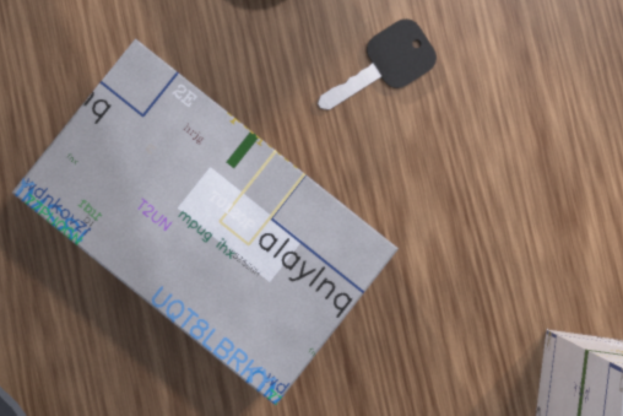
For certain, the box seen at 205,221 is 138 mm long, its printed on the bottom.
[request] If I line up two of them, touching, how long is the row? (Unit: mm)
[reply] 276
